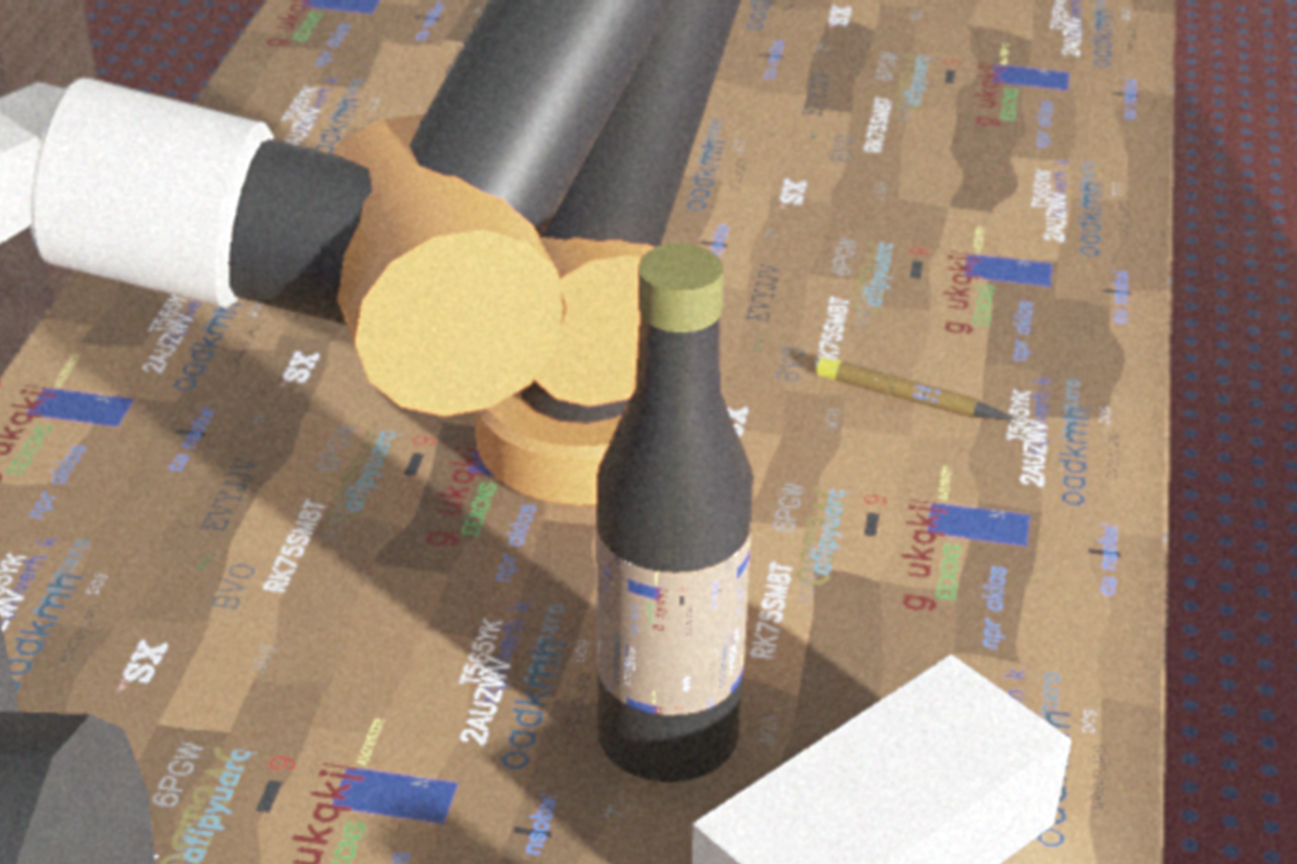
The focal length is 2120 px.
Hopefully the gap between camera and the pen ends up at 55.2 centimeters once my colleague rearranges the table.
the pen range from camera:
106.8 centimeters
